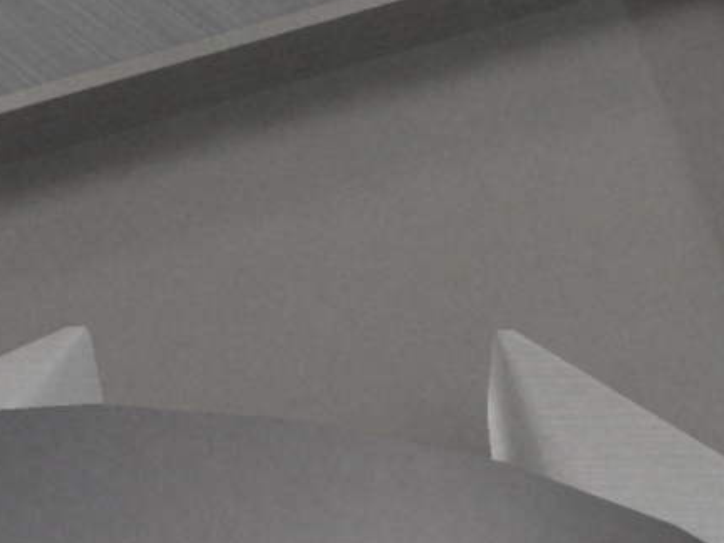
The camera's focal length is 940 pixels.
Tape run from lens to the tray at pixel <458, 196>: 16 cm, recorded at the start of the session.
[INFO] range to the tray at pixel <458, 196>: 16 cm
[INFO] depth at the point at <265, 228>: 16 cm
